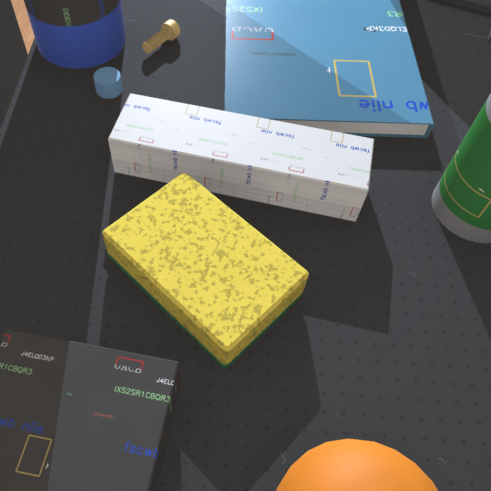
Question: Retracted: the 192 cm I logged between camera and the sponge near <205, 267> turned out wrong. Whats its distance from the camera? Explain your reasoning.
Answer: True span ≈ 10.9 cm
Edges: (143, 201), (270, 325)
Span in the image = sqrt((270 - 143)^2 + (325 - 201)^2) = 177 px
Focal length ≈ 540 px
Depth = focal length * true span / span in the image = 540 * 10.9 / 177 = 33.3 cm
